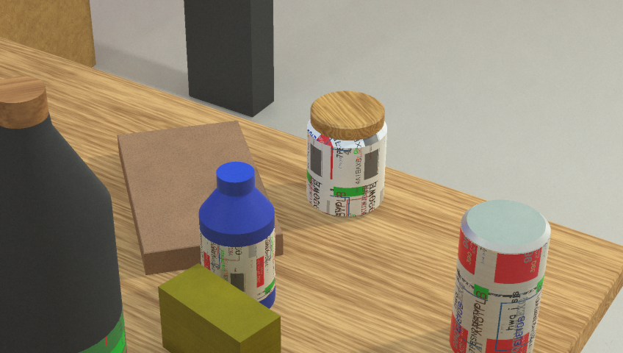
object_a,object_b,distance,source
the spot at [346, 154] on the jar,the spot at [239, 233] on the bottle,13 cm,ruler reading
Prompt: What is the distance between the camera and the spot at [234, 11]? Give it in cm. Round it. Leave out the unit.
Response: 186

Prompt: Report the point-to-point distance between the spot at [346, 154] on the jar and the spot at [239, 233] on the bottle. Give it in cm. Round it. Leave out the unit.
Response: 13

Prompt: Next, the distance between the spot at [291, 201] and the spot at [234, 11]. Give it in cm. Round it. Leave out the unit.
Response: 104

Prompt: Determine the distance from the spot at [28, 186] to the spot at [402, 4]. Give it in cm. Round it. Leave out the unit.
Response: 189

